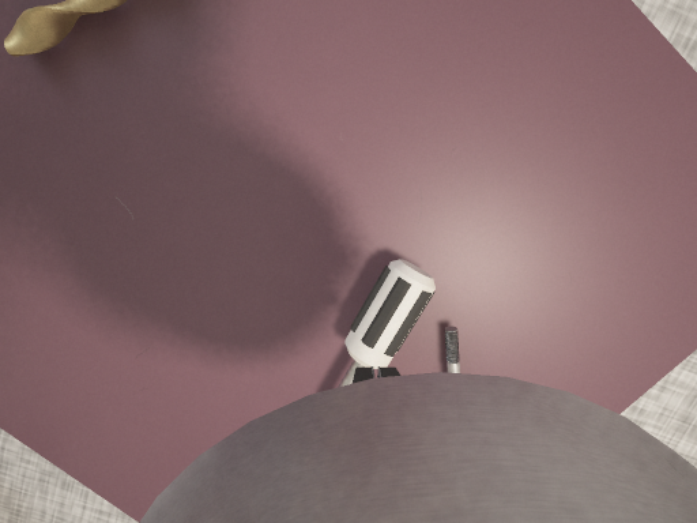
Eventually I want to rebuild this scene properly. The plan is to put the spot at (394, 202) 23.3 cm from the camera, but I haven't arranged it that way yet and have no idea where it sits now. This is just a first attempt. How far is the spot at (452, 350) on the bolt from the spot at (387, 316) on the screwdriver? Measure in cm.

4 cm

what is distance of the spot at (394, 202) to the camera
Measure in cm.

16 cm

